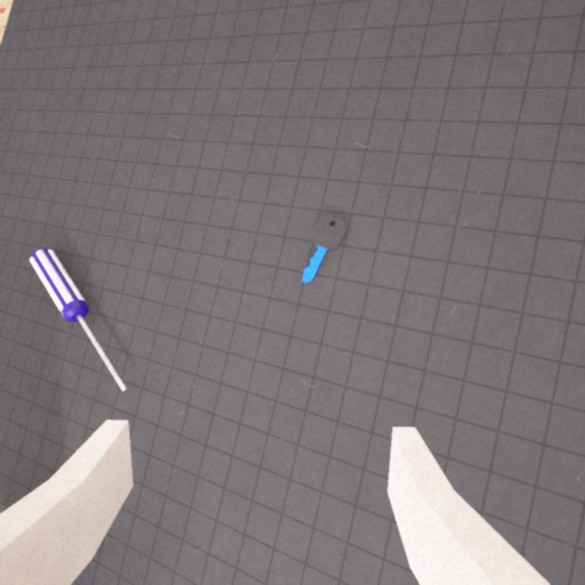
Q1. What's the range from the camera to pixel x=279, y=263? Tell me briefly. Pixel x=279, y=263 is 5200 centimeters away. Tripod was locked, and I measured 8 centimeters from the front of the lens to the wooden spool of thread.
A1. Roughly 31 centimeters. The 5200 centimeters figure must have the wrong number or unit.

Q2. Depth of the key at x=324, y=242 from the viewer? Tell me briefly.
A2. About 29.5 centimeters.

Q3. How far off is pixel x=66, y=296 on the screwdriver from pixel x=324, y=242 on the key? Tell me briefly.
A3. Around 22 centimeters.

